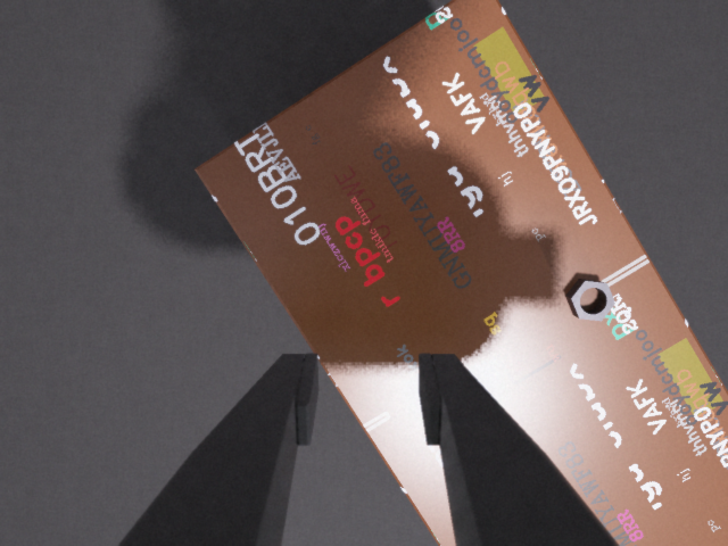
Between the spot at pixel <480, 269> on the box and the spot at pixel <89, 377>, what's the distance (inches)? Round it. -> around 7 inches
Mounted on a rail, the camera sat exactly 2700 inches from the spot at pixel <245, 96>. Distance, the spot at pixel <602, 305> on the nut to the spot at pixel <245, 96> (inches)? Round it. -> around 6 inches
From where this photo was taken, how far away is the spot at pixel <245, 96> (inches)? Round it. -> It looks closer to 9 inches, so I'd double-check that 2700 inches.
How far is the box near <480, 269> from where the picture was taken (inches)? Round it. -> around 6 inches
